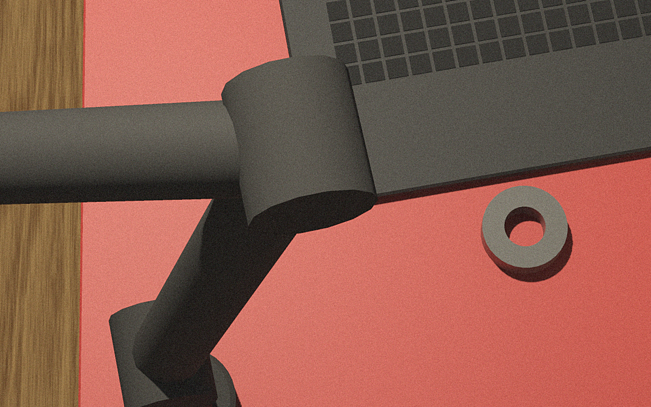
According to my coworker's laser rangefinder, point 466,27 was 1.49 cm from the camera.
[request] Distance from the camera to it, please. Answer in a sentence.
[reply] I think there's been a mix-up: it looks like 1.49 m, not 1.49 cm.
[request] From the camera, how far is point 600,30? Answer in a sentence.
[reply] That's 1.49 m.
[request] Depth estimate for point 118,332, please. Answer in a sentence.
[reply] I'd estimate 1.23 m.
